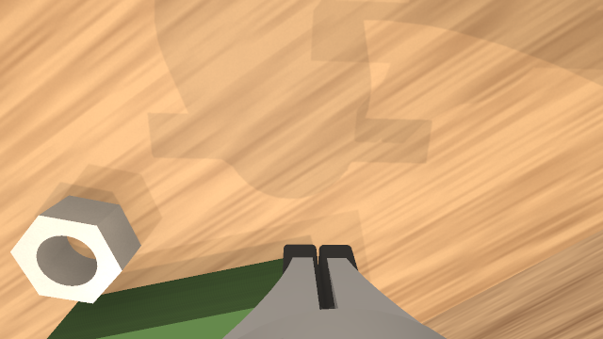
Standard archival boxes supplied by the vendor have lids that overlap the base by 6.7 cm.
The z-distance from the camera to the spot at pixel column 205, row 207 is 16.1 cm.
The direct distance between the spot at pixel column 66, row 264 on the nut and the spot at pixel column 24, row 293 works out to 3.9 cm.
